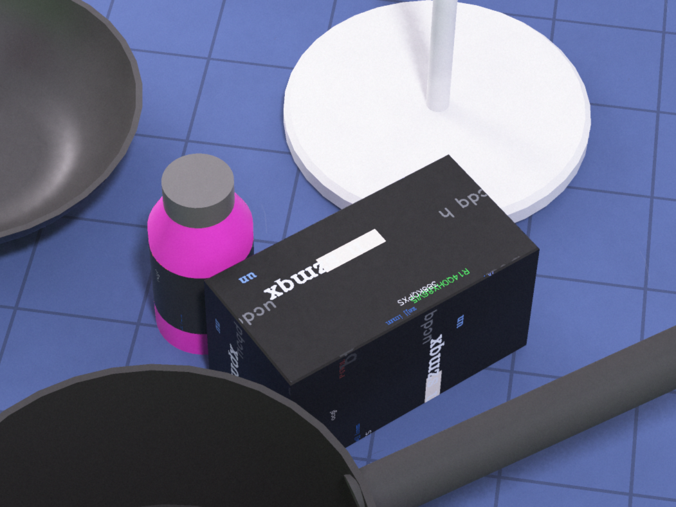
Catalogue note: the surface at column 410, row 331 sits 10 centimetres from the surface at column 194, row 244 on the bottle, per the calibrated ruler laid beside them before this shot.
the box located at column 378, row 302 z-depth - 87 centimetres.
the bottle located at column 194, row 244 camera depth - 89 centimetres.
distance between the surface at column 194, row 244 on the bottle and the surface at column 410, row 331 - 10 centimetres.
